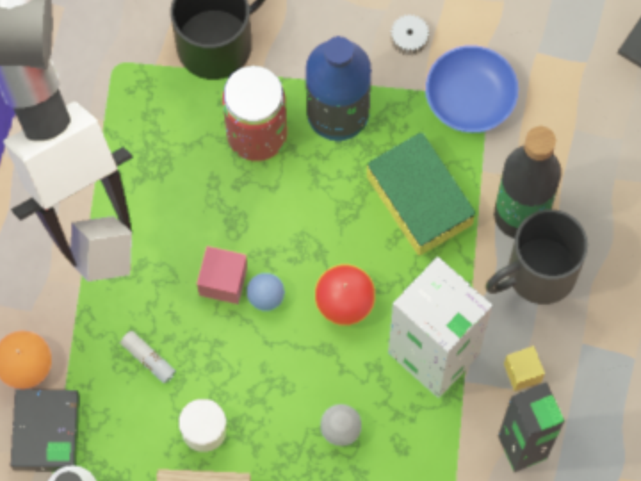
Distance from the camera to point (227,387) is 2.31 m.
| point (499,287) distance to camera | 2.31 m |
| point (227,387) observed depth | 2.31 m |
